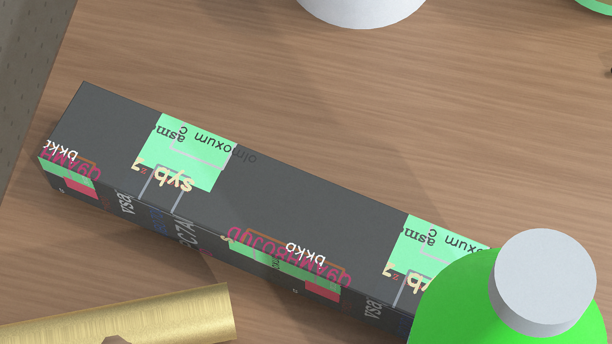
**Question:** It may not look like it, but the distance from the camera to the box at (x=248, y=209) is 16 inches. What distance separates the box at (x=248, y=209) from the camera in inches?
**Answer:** 16 inches

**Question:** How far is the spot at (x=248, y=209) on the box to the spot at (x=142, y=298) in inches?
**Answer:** 1.9 inches

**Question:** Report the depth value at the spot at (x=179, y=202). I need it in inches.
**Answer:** 16 inches

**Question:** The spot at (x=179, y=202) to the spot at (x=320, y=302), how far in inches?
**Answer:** 2.5 inches

